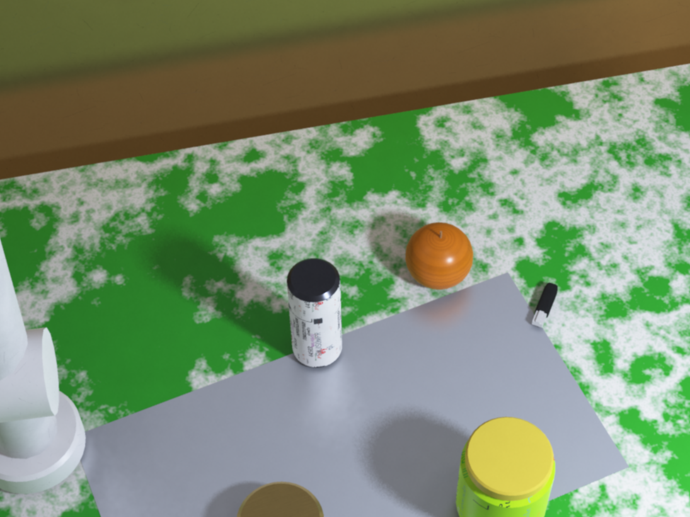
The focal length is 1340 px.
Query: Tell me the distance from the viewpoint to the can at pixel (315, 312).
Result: approximately 1.33 m
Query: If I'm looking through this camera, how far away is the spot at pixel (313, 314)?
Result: approximately 1.34 m
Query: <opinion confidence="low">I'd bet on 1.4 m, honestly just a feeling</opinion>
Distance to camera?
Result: approximately 1.34 m
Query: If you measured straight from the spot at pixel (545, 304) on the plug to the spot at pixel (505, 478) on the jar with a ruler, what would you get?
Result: approximately 0.28 m
